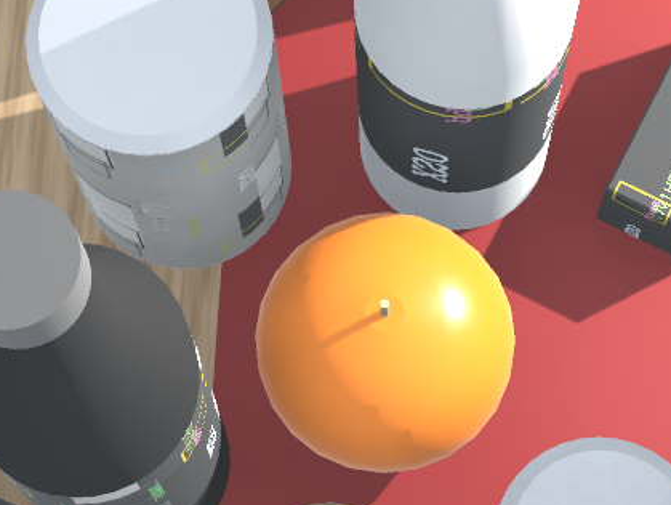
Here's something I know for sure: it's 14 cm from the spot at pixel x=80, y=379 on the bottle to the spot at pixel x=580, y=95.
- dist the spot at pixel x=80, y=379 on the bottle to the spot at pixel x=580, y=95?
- 14 cm
